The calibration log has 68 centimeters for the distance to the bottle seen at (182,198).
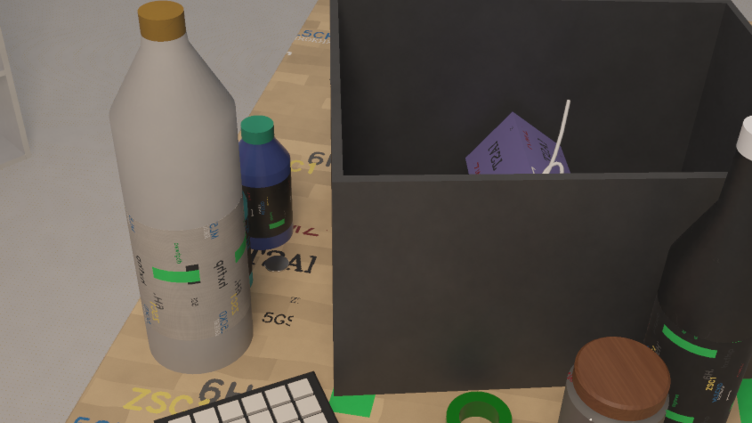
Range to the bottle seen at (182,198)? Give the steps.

Distance ≈ 68.0 cm (from the question)
No estimate is needed, so the answer is 68.0 cm.
